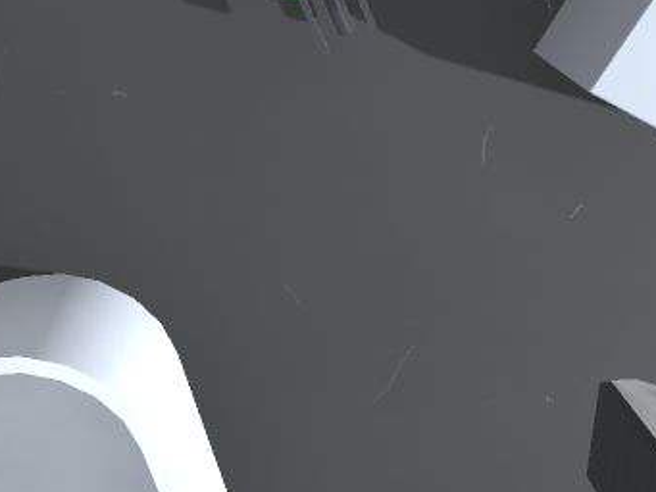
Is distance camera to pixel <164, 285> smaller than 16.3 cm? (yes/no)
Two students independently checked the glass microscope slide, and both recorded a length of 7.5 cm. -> no
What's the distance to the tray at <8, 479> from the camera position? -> around 27.6 cm
